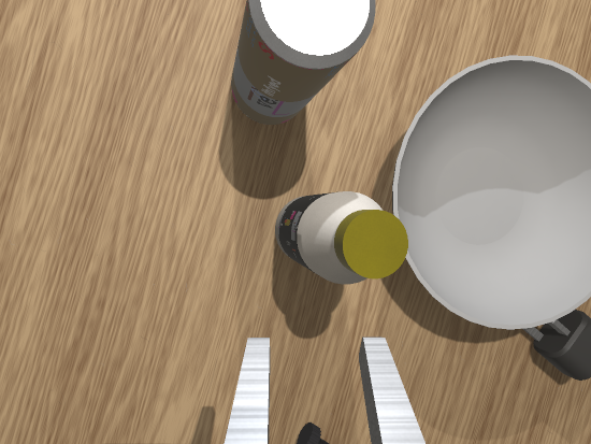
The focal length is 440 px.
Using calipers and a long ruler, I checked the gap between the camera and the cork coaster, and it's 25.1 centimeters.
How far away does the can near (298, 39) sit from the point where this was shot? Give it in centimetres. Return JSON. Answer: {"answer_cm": 17.7}
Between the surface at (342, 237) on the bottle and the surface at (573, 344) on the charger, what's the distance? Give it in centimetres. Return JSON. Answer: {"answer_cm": 24.3}
